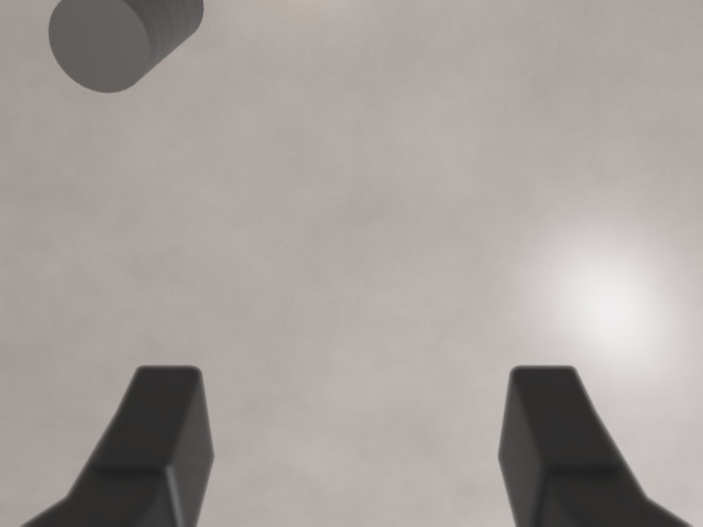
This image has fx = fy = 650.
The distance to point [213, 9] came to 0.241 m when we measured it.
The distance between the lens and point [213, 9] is 0.241 m.
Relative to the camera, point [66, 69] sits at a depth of 0.179 m.
